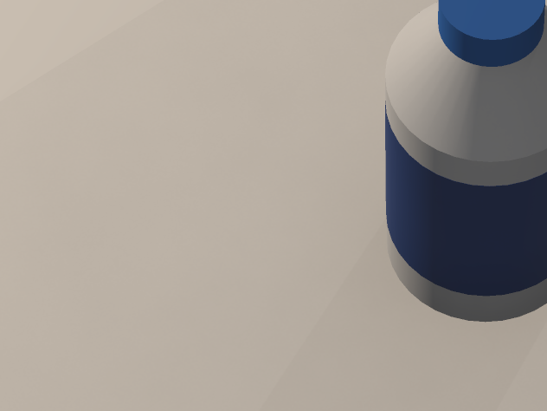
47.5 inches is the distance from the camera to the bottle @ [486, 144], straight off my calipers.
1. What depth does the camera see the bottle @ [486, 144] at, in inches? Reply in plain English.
The z-distance from the camera to the bottle @ [486, 144] is 47.5 inches.
